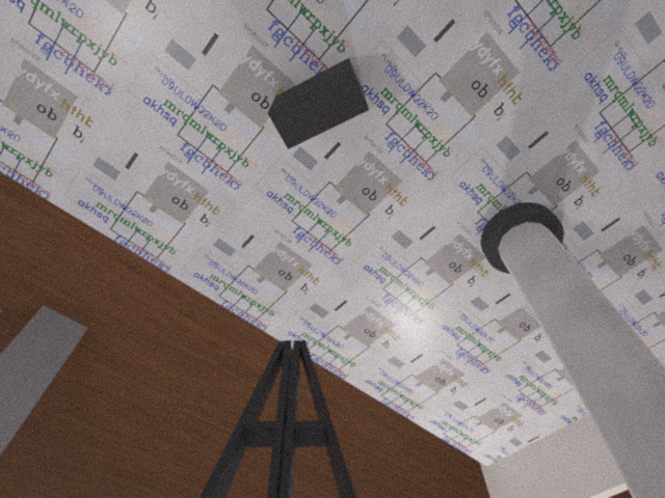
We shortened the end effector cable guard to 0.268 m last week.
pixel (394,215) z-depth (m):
0.487
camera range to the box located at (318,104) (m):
0.357
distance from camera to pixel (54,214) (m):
1.257
